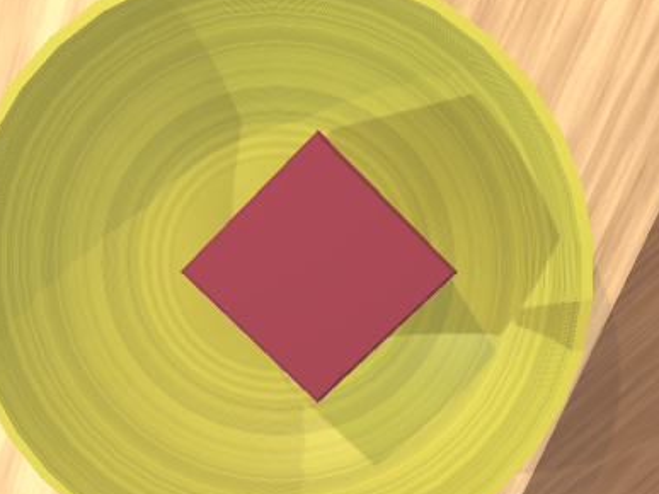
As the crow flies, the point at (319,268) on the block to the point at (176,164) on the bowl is 7.3 centimeters.
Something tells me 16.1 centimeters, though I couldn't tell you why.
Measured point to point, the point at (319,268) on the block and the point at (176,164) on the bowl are 7.3 centimeters apart.
